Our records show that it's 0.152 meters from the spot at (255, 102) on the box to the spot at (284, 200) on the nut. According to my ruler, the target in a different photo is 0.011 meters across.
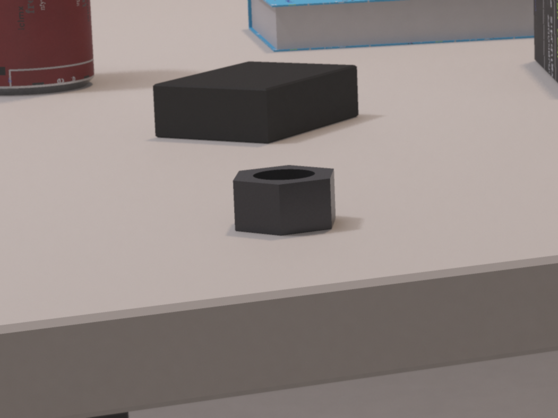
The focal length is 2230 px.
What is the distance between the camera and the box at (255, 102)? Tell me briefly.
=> 0.727 meters from the camera.
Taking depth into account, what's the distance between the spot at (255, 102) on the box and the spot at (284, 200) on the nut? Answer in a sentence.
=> It comes to 0.152 meters.
